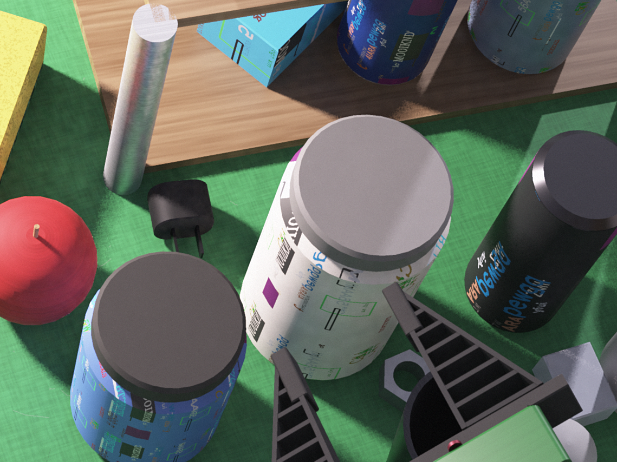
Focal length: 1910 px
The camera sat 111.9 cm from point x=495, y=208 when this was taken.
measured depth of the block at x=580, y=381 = 105.5 cm
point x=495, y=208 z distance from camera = 111.9 cm
